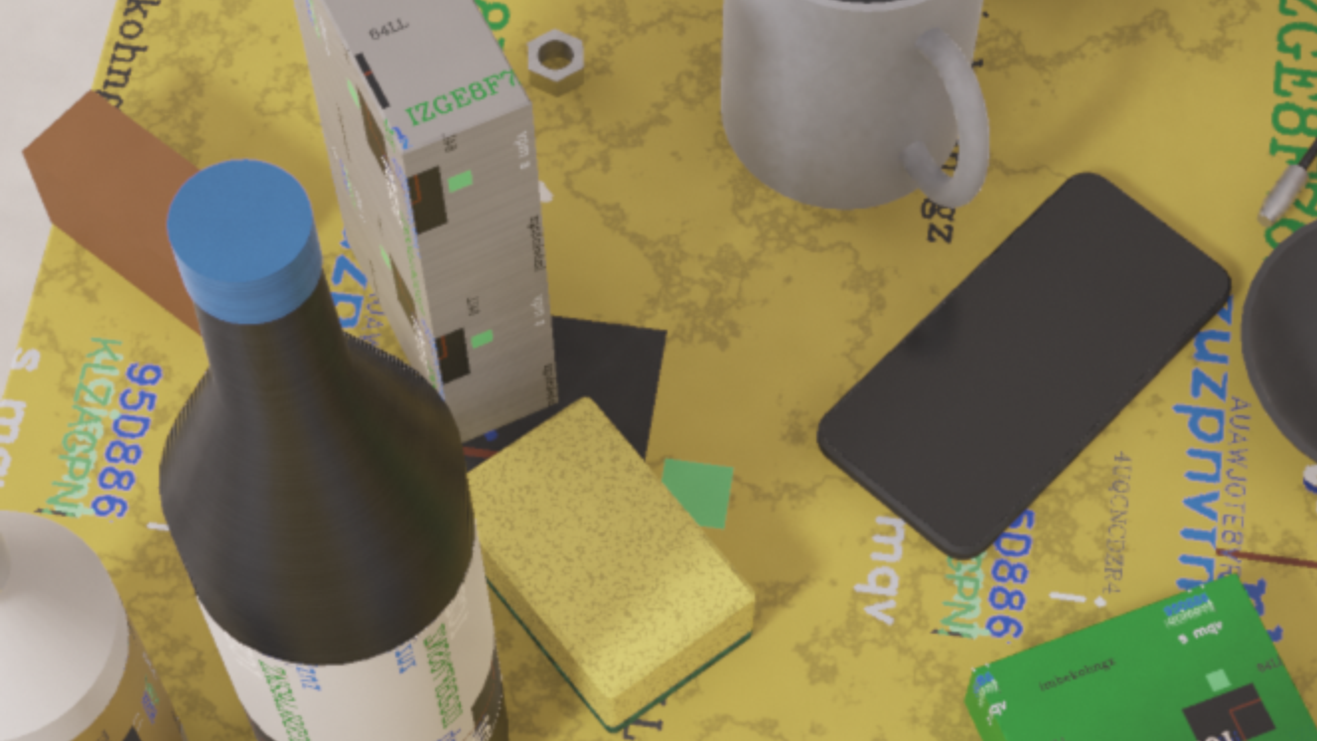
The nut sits 908 mm from the camera.
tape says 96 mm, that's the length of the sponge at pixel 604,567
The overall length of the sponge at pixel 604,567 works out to 96 mm.
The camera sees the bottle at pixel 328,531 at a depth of 614 mm.
